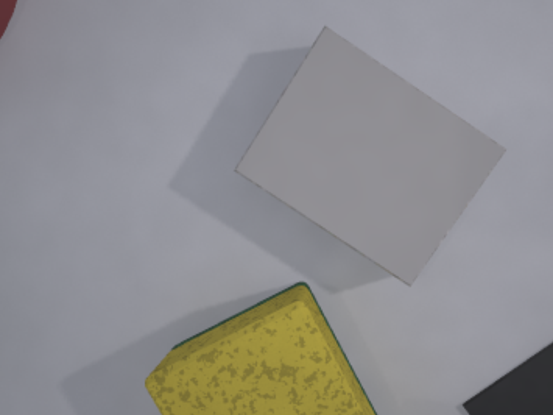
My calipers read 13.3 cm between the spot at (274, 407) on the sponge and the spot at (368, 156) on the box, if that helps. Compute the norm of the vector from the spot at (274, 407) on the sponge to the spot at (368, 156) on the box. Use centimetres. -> 13.3 cm
